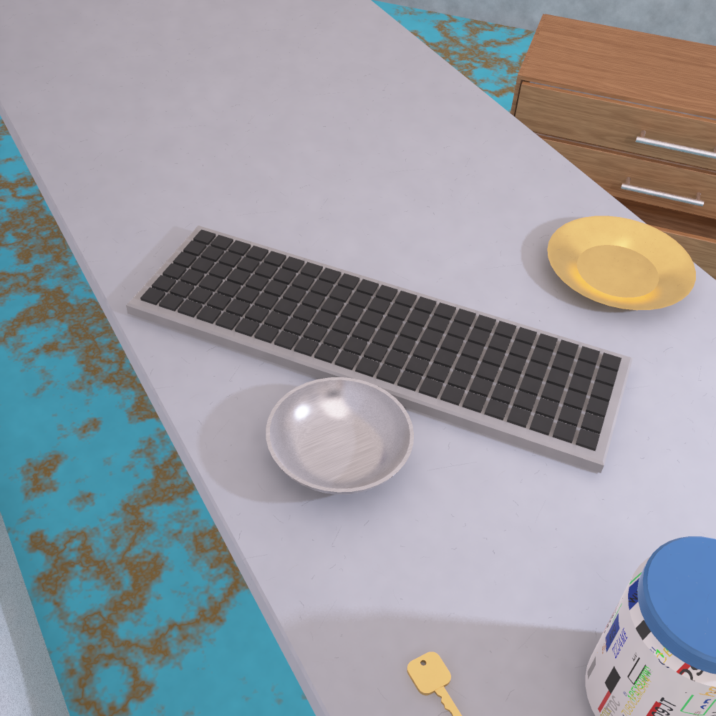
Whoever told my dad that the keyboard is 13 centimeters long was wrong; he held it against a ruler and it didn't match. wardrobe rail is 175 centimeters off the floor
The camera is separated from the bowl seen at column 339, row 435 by 72 centimeters.
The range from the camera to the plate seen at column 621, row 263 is 89 centimeters.
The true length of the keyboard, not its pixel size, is 43 centimeters.
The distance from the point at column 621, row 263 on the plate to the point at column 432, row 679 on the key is 49 centimeters.
